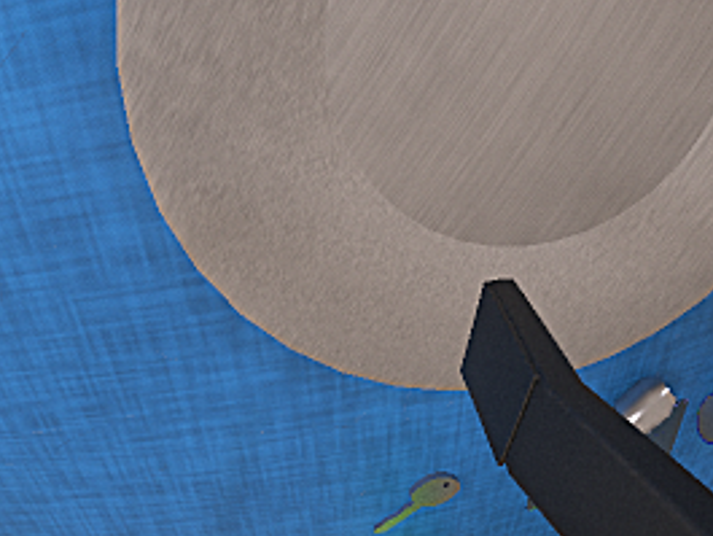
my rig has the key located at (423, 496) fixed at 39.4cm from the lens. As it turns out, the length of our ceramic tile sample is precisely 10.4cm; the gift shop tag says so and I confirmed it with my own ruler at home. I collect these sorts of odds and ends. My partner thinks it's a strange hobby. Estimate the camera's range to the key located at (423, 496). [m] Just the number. 0.394
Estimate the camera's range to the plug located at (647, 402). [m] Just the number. 0.361
